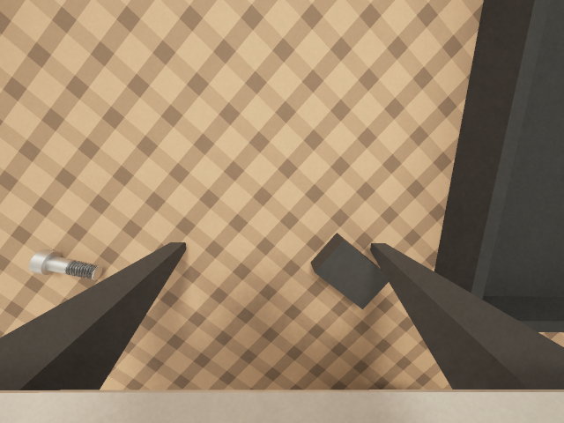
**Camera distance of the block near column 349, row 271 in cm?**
13.2 centimetres.

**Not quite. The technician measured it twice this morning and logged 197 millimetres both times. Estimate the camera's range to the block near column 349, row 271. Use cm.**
19.7 centimetres.

